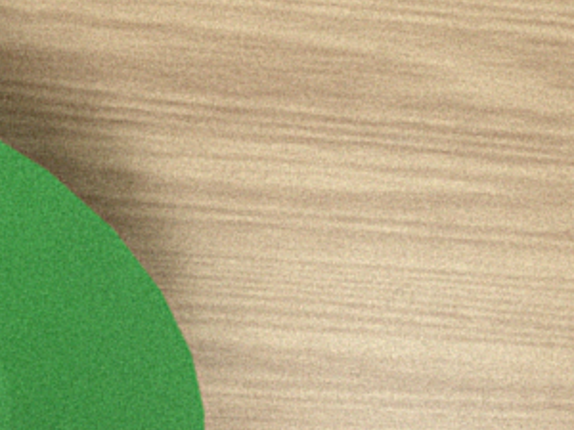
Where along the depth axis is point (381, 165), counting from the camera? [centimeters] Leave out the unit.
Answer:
26.2
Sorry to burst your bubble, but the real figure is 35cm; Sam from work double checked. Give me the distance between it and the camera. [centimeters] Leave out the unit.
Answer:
35
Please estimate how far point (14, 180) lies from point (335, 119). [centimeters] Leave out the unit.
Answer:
9.8
